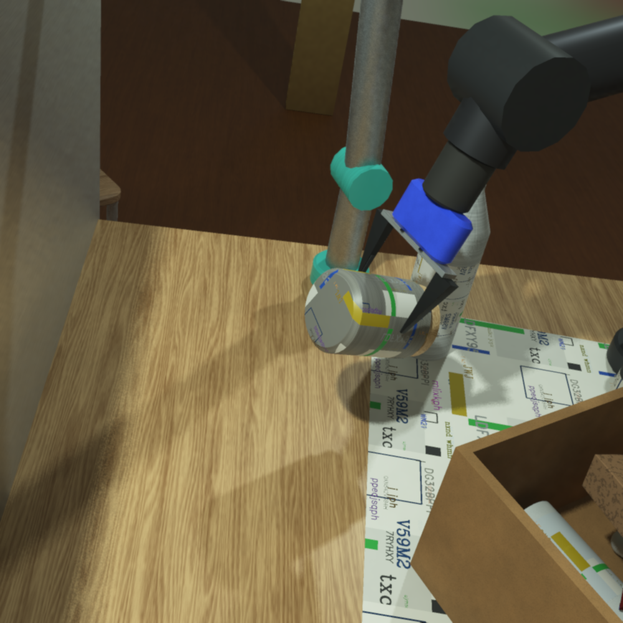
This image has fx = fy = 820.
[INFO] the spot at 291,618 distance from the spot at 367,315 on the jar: 0.289 metres
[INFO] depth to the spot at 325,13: 3.502 metres
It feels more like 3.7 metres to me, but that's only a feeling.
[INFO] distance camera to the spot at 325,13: 3.502 metres
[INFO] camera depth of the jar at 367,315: 0.794 metres
